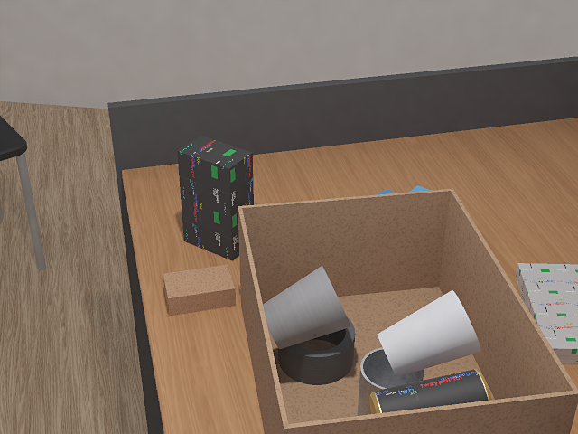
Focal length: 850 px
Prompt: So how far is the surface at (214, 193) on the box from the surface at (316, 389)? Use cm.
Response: 34.9cm

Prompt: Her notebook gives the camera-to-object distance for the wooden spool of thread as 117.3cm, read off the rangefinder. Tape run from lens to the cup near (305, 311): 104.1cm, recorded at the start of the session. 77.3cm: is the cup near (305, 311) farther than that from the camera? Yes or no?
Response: Yes

